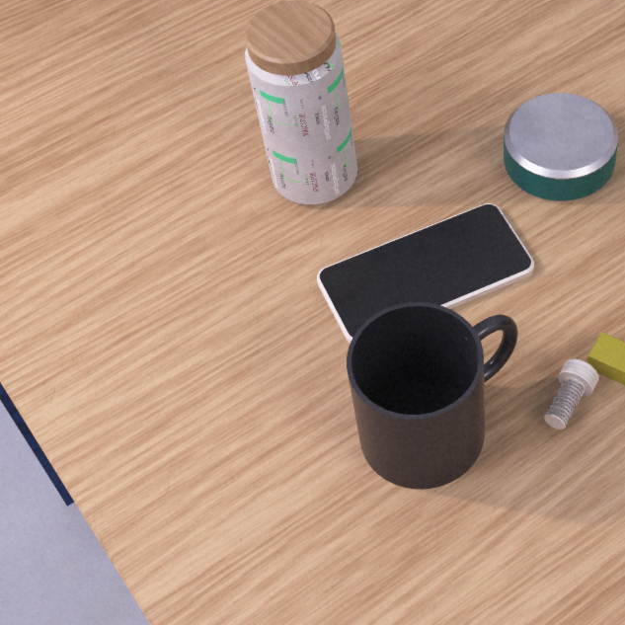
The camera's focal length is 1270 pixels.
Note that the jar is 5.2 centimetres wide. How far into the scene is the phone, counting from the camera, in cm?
~74.6 centimetres
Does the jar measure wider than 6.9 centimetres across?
No
